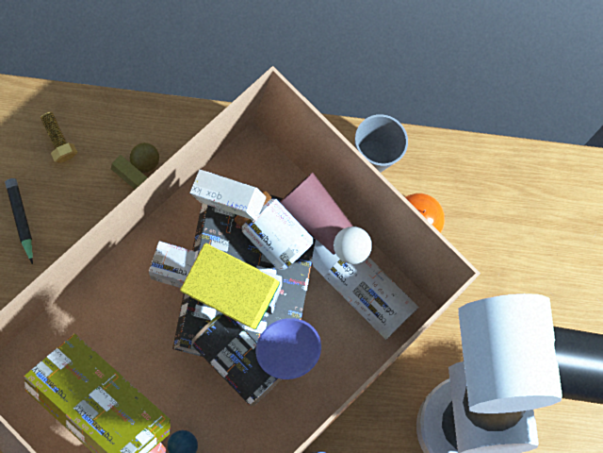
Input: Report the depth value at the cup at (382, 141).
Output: 2.89 metres
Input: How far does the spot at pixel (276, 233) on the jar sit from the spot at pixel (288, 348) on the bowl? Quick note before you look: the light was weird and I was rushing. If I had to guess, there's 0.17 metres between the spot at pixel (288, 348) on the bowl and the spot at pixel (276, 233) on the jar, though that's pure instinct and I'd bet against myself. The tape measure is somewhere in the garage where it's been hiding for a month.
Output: 0.16 metres
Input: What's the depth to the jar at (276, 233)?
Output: 2.67 metres
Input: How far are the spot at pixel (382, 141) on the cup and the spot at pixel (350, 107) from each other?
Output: 0.69 metres
